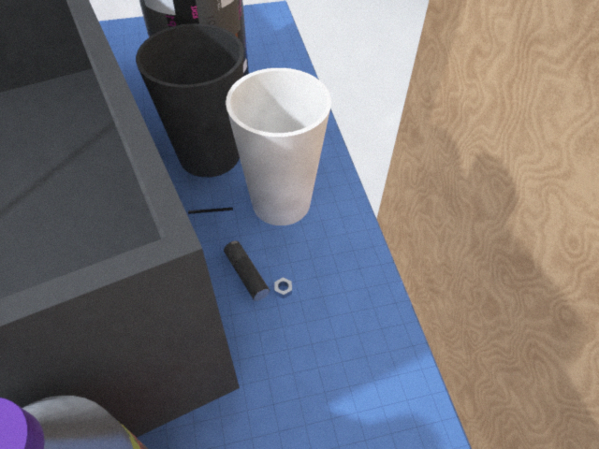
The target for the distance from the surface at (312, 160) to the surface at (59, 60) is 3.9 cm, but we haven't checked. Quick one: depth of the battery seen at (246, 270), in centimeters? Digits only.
36.1
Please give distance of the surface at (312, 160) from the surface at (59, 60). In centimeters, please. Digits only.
32.5
